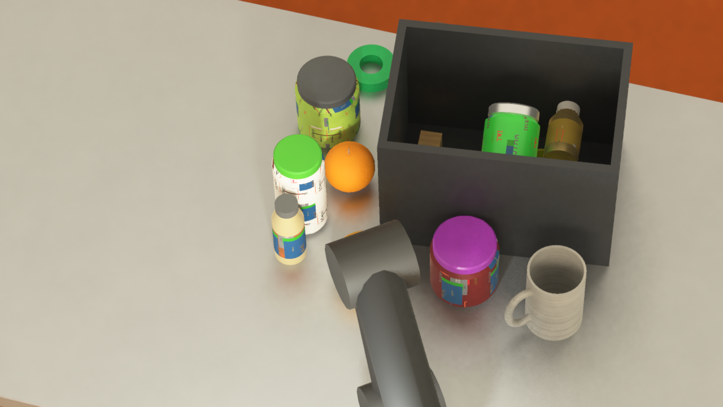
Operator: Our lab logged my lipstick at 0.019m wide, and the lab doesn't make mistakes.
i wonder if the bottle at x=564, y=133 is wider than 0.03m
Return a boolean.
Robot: true
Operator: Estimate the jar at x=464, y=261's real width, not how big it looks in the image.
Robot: 0.09m
